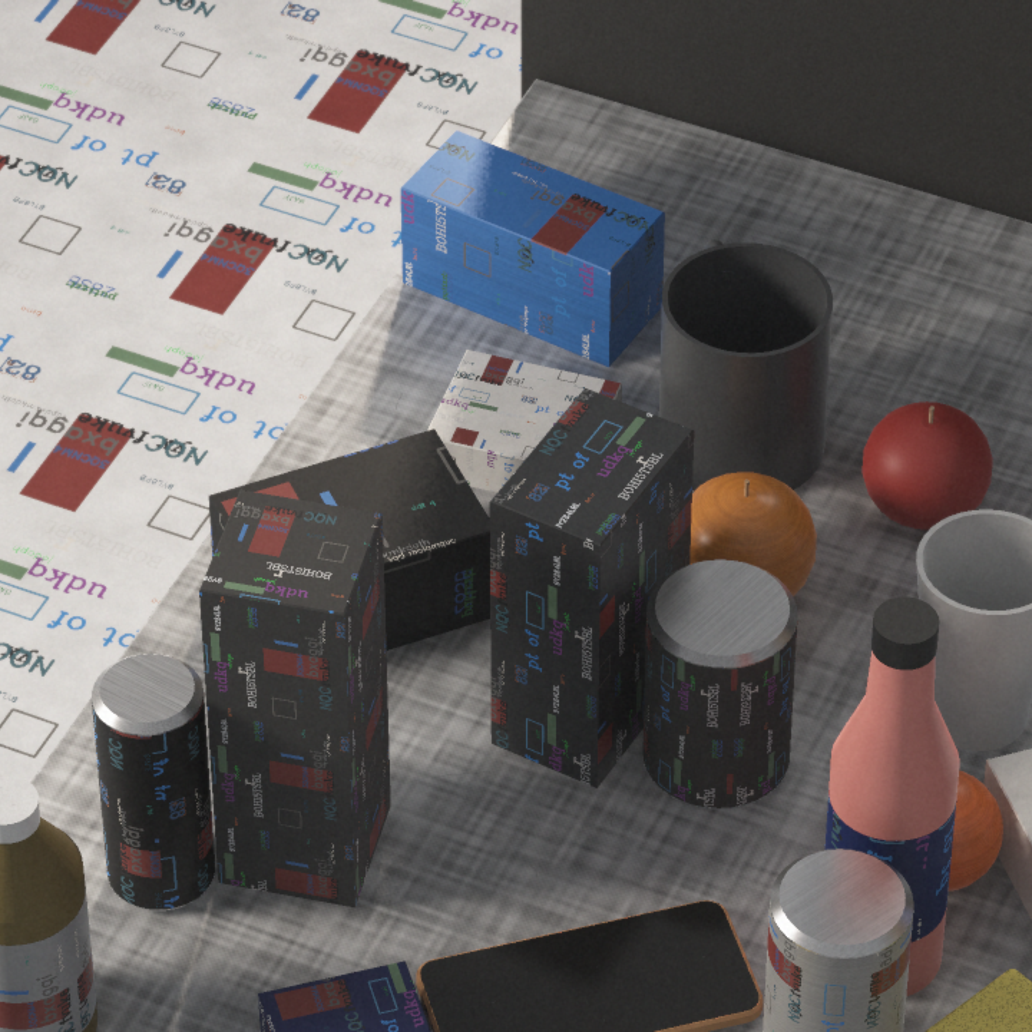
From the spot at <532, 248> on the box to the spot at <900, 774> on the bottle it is 0.51 m.
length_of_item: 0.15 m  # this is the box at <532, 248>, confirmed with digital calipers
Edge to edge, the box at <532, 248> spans 0.09 m.
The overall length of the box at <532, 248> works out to 0.15 m.
